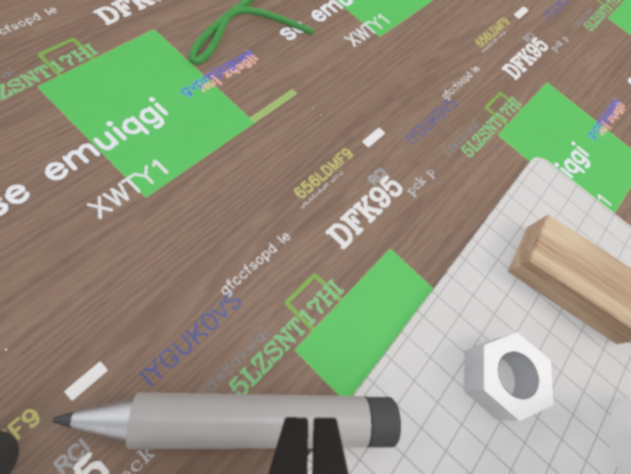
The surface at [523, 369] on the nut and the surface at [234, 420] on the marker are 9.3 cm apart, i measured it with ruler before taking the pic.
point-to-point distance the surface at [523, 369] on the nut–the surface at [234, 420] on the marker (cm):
9.3
